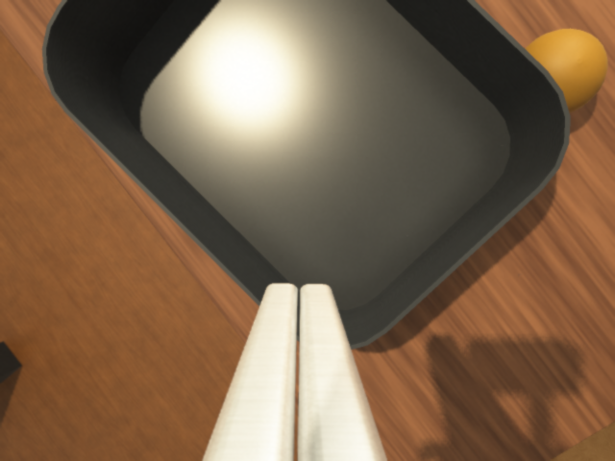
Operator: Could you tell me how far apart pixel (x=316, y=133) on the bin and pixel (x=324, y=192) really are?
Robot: Roughly 4.8 centimeters
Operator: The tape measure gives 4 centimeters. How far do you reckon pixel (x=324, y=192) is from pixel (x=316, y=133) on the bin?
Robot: 4 centimeters
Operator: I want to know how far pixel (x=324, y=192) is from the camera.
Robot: Roughly 27.3 centimeters
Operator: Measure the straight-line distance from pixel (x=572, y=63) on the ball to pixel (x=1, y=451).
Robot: Roughly 169.3 centimeters
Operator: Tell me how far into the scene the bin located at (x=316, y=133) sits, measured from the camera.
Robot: Roughly 27 centimeters
